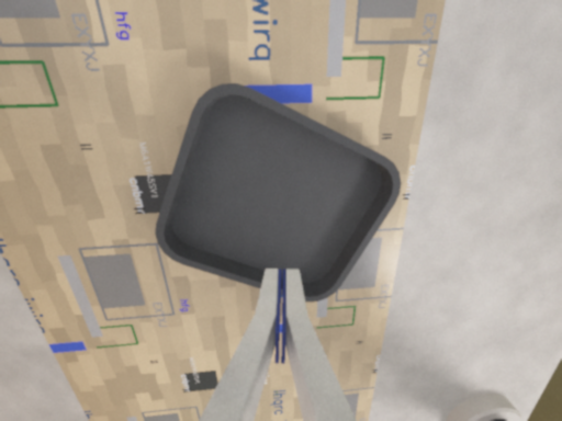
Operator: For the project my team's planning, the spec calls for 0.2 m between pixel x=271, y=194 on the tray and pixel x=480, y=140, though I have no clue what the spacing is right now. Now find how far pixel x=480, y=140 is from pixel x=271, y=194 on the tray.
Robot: roughly 0.168 m
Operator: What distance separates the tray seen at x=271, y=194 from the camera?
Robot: roughly 0.195 m
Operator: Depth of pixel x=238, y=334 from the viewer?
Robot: roughly 0.252 m
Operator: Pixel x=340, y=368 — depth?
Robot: roughly 0.285 m
